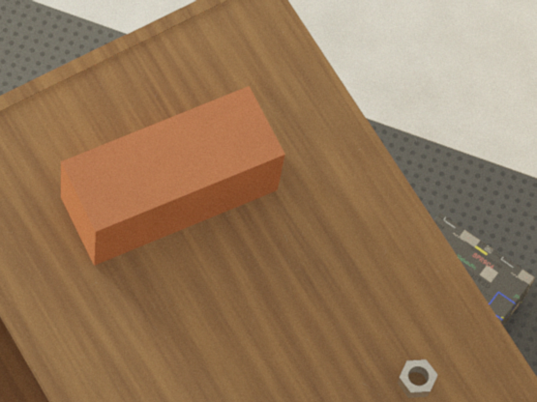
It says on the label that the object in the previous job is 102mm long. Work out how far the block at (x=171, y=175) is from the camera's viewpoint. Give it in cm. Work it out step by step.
Actual span ≈ 10.6 cm
Edge pixels: (71, 216), (273, 133)
Apparent span = sqrt((273 - 71)^2 + (216 - 133)^2) = 218 px
Focal length ≈ 2320 px
Depth = focal length * actual span / apparent span = 2320 * 10.6 / 218 = 112.8 cm
